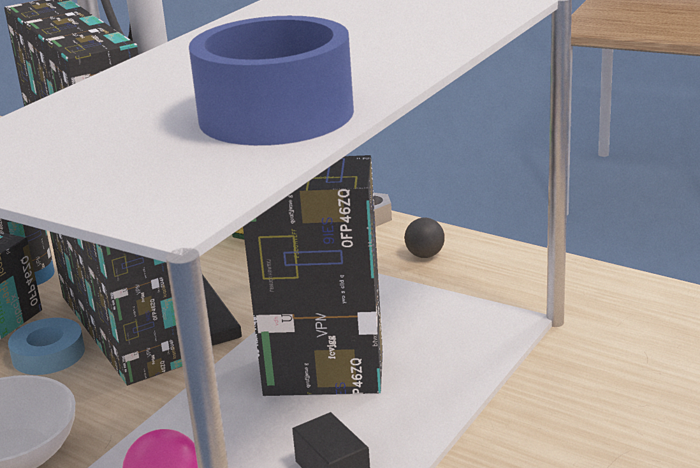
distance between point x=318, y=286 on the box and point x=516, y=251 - 31.7 cm
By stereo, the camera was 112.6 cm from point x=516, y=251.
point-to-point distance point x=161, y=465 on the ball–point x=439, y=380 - 25.5 cm
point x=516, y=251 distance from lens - 112.6 cm
